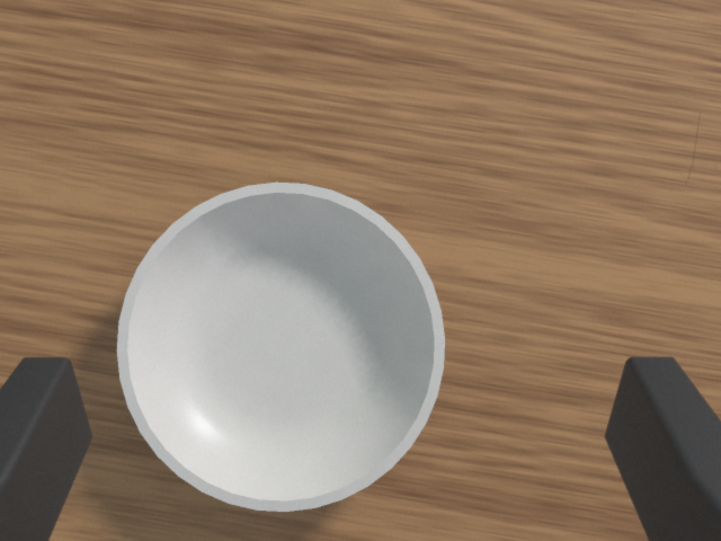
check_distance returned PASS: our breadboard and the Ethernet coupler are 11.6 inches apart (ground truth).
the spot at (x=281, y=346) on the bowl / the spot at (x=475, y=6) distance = 4.9 inches.
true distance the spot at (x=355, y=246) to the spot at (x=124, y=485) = 4 inches.
